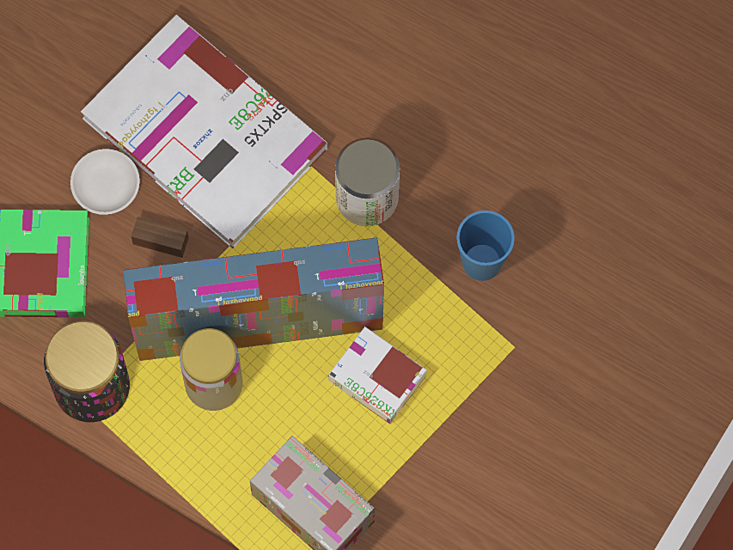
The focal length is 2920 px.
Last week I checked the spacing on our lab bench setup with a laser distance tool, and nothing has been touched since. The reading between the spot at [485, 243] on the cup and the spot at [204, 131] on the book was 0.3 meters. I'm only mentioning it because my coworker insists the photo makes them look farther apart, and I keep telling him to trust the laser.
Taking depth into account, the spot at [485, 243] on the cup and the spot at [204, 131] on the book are 0.3 meters apart.
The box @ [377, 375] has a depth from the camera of 2.83 meters.
